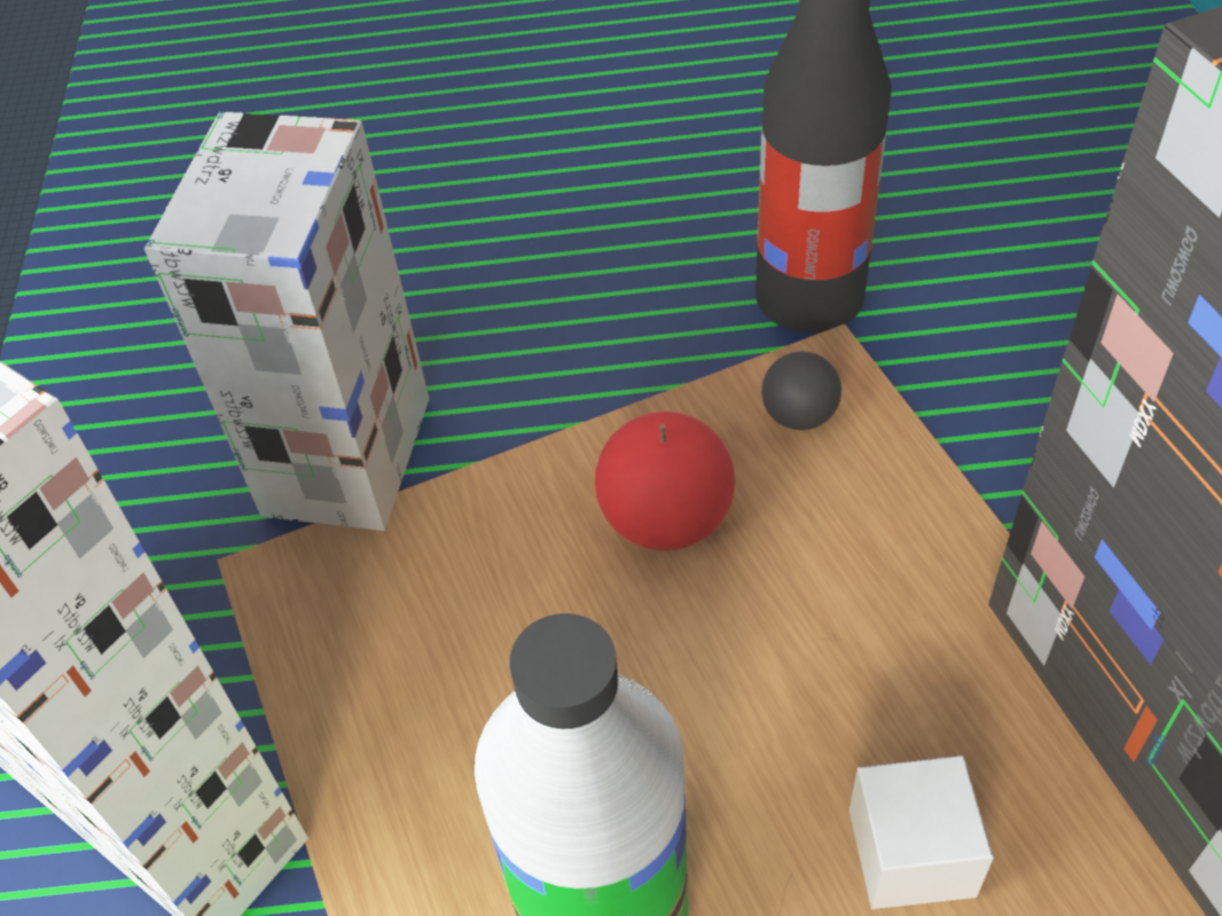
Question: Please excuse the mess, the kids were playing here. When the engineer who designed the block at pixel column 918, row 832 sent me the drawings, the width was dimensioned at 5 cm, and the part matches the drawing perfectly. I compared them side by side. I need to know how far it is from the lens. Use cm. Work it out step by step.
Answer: Physical size = 5.0 cm (given)
Opposite edges: (856, 839), (982, 824)
Size in the image = sqrt((982 - 856)^2 + (839 - 824)^2) = 127 px
Focal length: about 1360 px
Distance = focal length * physical size / size in the image = 1360 * 5.0 / 127 = 53.5 cm
